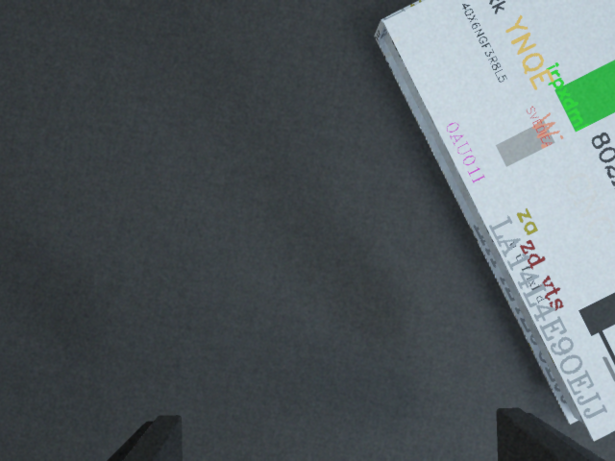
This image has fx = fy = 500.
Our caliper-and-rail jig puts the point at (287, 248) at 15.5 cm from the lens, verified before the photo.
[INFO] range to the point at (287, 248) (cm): 15.5
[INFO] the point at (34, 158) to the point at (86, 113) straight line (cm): 2.1
